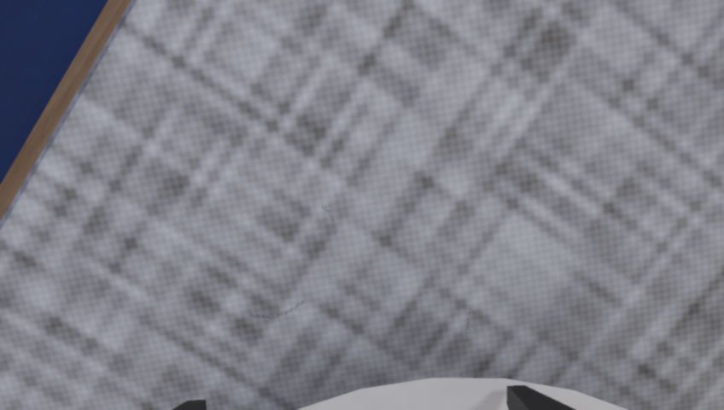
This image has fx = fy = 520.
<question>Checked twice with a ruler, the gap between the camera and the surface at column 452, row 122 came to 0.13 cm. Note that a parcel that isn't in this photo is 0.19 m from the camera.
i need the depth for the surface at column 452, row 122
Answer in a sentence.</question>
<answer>I think there's been a mix-up: it looks like 0.13 m, not 0.13 cm.</answer>
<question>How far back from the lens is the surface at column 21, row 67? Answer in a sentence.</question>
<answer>The surface at column 21, row 67 sits about 0.72 m away.</answer>
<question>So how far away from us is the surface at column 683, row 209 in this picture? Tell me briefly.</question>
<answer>About 0.14 m from the camera.</answer>
